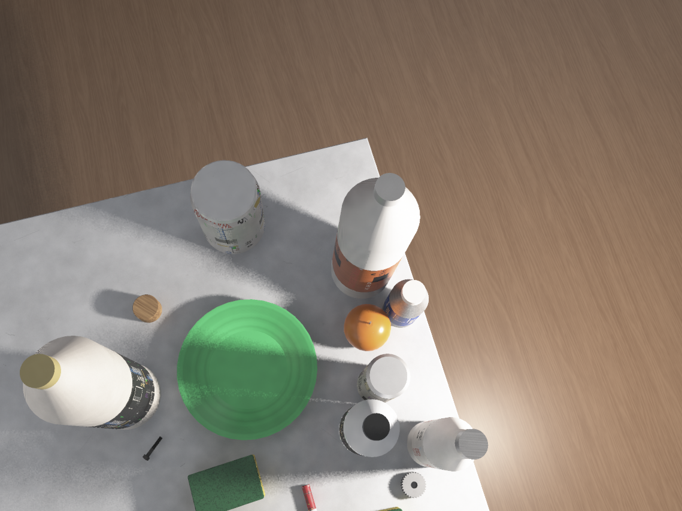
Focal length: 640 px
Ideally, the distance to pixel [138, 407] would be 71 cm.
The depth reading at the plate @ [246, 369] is 87 cm.
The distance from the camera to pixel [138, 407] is 76 cm.
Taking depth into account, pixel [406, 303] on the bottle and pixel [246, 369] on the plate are 24 cm apart.
